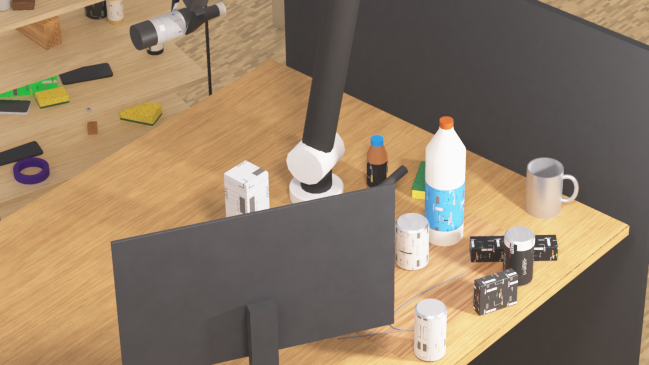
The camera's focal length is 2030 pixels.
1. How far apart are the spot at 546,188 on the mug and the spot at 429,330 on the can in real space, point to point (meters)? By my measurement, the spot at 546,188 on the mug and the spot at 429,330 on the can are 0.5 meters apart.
0.5 meters
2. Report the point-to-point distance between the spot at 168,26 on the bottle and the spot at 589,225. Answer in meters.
0.92 meters
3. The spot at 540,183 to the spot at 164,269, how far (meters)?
0.95 meters
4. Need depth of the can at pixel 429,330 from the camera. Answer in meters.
3.63 meters
